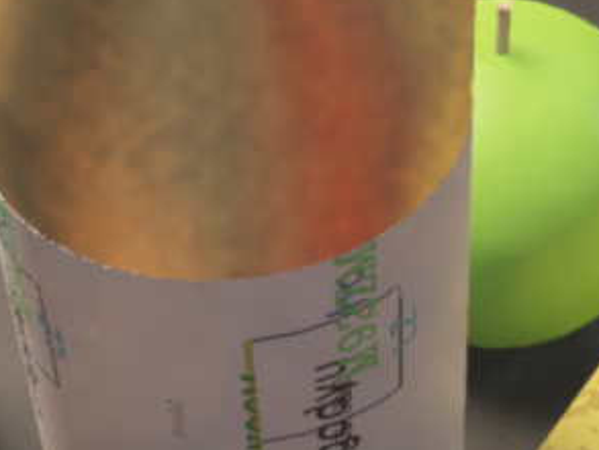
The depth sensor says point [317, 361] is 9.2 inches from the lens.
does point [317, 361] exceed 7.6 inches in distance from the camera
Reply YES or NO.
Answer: YES
